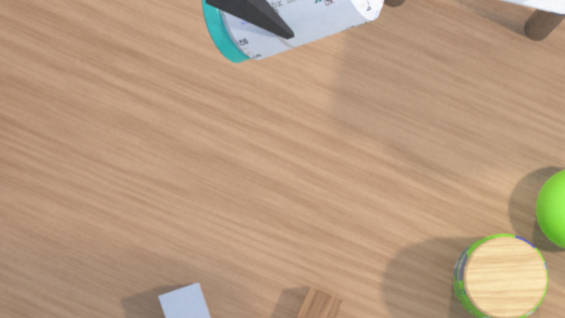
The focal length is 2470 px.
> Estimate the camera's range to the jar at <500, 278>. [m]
2.15 metres
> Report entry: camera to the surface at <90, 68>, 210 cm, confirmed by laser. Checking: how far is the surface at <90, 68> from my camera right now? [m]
2.1 metres
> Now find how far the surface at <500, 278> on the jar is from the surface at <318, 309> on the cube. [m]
0.16 metres
